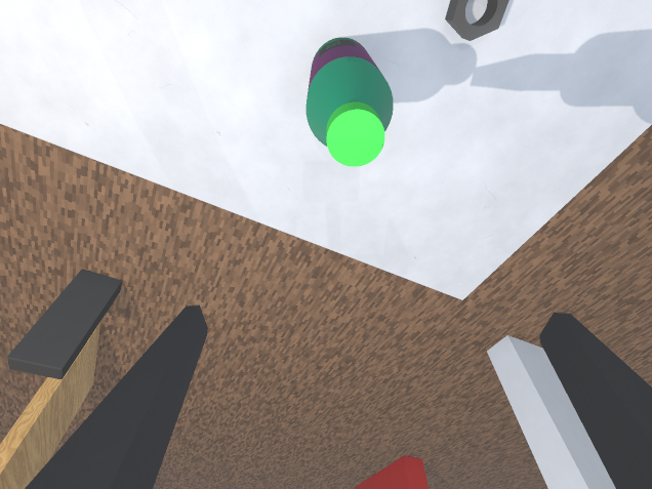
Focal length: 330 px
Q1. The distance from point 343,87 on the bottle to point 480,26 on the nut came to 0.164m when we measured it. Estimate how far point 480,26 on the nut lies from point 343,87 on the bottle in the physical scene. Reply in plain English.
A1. As the crow flies, point 343,87 on the bottle to point 480,26 on the nut is 0.164m.

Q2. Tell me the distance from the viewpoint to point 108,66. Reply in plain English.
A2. The camera depth at point 108,66 is 0.299m.

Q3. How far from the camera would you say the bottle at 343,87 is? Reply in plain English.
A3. Relative to the camera, the bottle at 343,87 sits at a depth of 0.185m.

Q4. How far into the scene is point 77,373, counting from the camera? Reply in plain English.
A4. In camera coordinates, point 77,373 has a depth of 1.511m.

